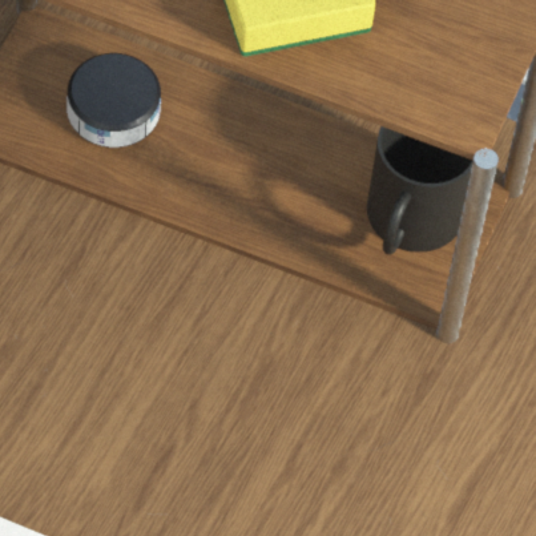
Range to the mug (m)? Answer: 2.88 m
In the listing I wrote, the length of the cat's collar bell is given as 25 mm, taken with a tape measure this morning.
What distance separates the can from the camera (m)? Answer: 3 m
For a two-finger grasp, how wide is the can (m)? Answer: 0.08 m
